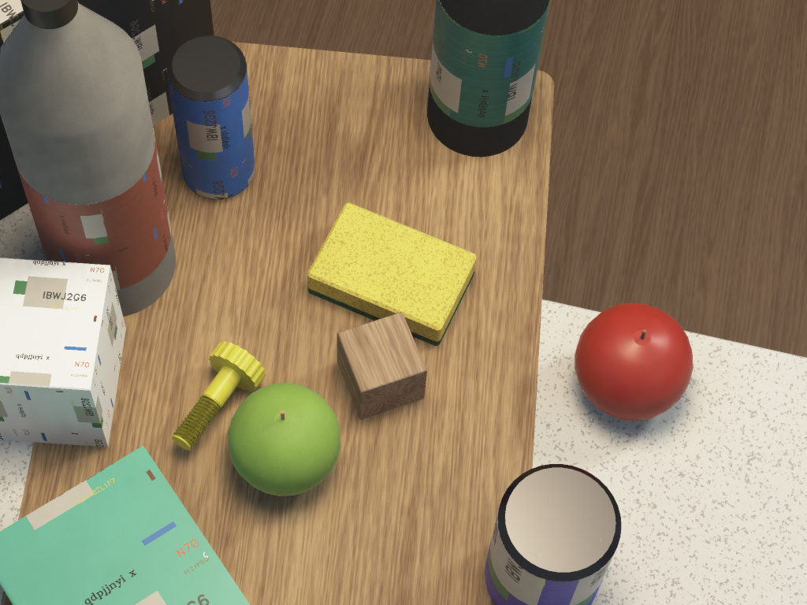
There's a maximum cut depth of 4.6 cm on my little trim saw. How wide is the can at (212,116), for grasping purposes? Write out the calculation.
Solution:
Depth: about 115.0 cm
Opposite edges: (174, 123), (249, 111)
Apparent size = sqrt((249 - 174)^2 + (123 - 111)^2) = 76 px
Focal length: about 1700 px
Real size = depth * apparent size / focal length = 115.0 * 76 / 1700 = 5.1 cm
